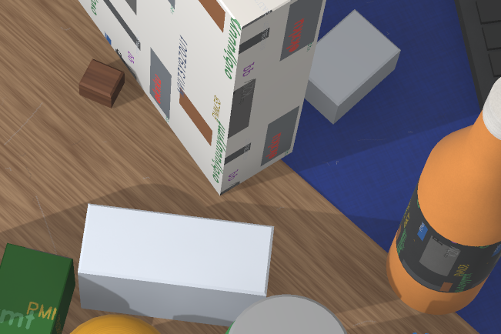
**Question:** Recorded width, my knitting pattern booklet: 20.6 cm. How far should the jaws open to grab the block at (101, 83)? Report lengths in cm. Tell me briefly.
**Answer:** Edge to edge, the block at (101, 83) spans 2.5 cm.

